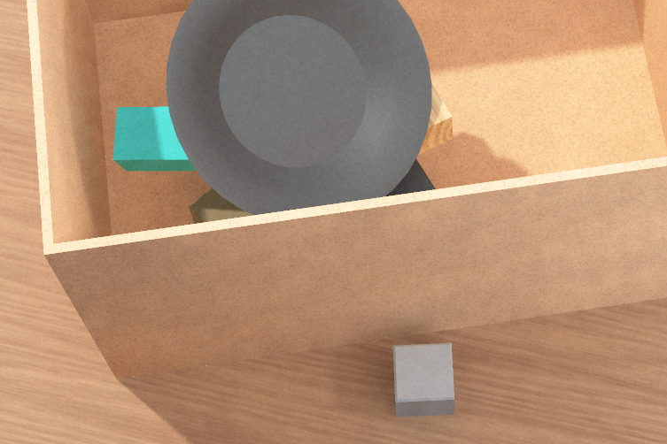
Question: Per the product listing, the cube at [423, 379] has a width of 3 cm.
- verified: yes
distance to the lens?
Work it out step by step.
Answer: Physical span = 3.0 cm (as stated)
Opposite edges: (394, 381), (452, 378)
Apparent span = √((452 − 394)² + (381 − 378)²) = 58 px
Focal length ≈ 1730 px
Depth = focal length × physical span / apparent span = 1730 × 3.0 / 58 = 89.5 cm
